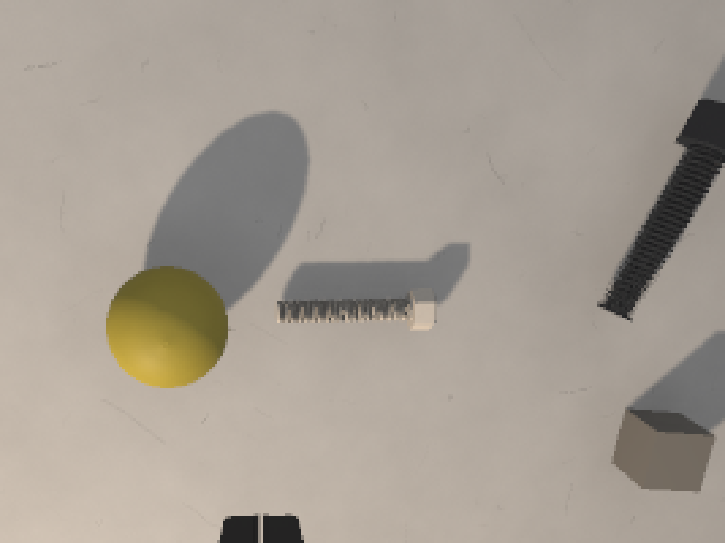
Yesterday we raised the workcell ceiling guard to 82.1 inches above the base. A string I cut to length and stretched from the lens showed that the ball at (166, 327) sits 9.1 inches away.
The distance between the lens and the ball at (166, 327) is 9.1 inches.
